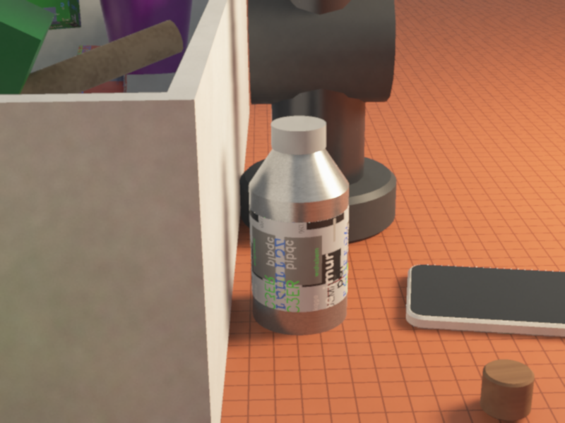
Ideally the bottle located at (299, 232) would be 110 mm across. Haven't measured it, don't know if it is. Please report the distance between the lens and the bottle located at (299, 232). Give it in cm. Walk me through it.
Actual size ≈ 5.4 cm
Edge pixels: (250, 225), (347, 225)
Apparent size = 347 - 250 = 97 px
Focal length ≈ 880 px
Distance from the camera = focal length · actual size / apparent size = 880 · 5.4 / 97 = 49.0 cm
